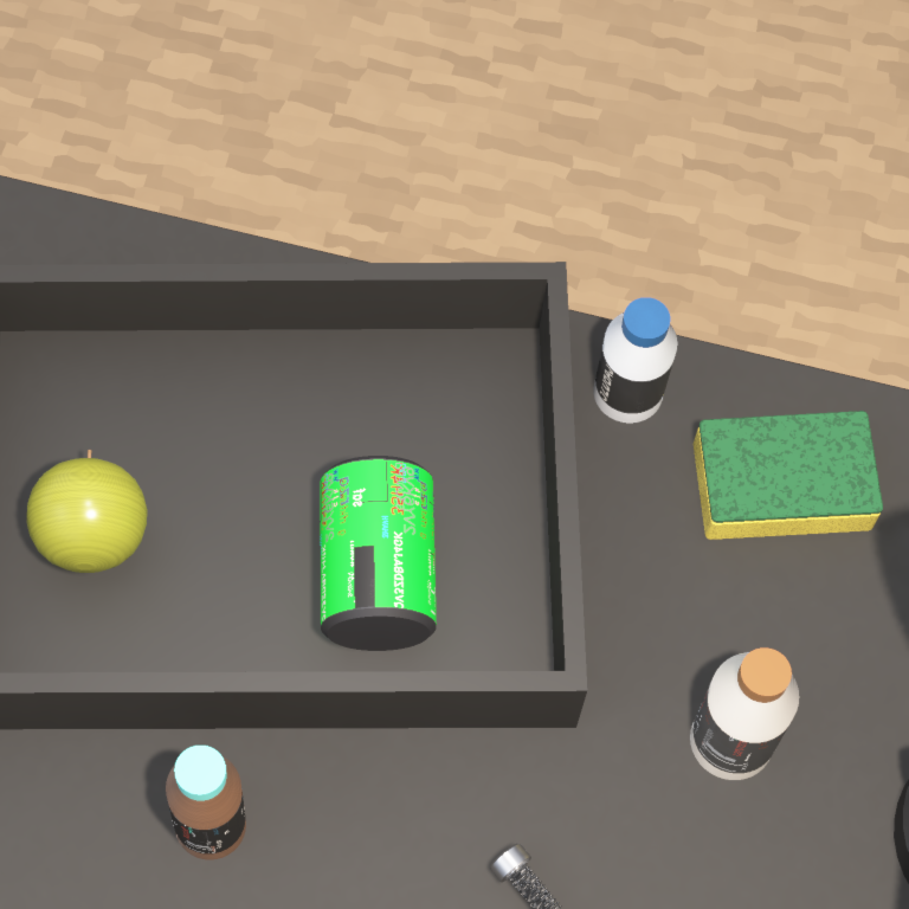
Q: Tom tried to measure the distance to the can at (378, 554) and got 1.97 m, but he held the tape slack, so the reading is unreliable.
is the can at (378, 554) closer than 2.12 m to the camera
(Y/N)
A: Y
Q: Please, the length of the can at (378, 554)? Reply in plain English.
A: Looks like 0.13 m.
